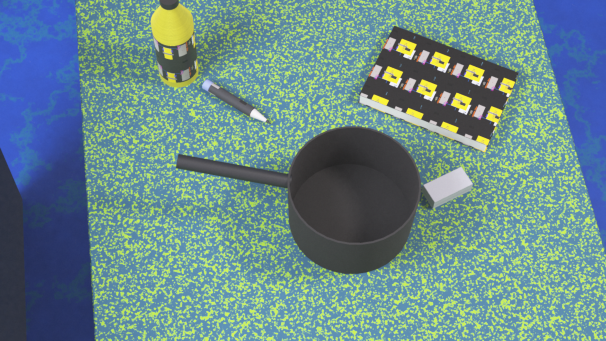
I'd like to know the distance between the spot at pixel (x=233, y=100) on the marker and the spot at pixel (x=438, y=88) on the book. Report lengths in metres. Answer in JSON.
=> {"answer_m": 0.34}
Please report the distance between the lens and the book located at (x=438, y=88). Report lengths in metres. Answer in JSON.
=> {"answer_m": 1.92}
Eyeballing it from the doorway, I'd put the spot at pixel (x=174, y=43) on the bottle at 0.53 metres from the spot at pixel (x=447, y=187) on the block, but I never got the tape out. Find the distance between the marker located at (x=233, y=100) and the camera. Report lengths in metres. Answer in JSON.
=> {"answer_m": 1.91}
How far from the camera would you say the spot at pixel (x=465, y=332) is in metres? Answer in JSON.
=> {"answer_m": 1.74}
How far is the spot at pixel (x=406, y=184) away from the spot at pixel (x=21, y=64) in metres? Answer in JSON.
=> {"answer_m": 1.35}
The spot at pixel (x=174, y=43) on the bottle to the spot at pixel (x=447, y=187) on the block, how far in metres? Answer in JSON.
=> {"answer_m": 0.49}
